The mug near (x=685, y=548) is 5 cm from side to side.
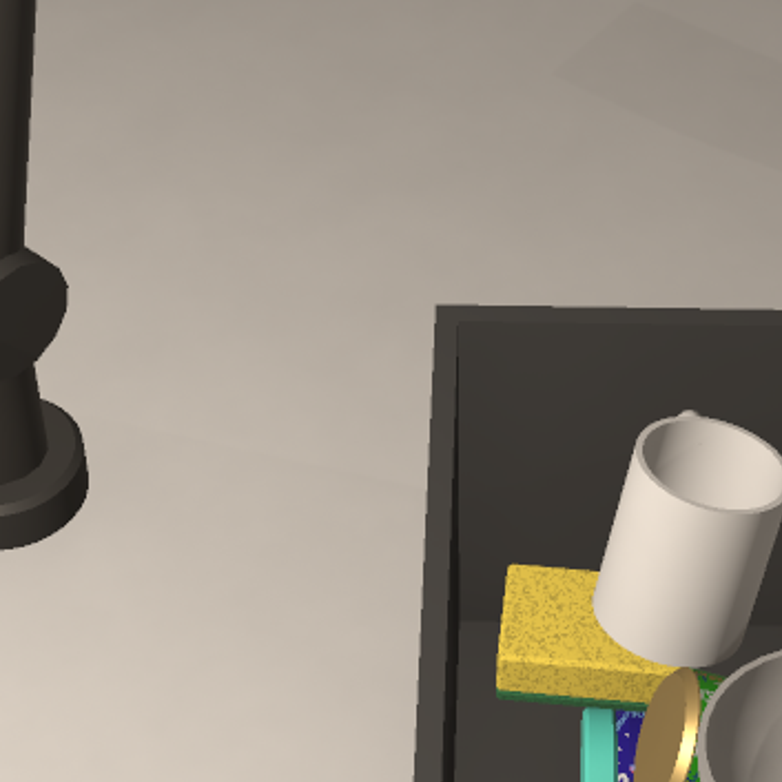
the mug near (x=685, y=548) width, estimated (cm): 5
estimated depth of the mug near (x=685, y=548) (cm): 77
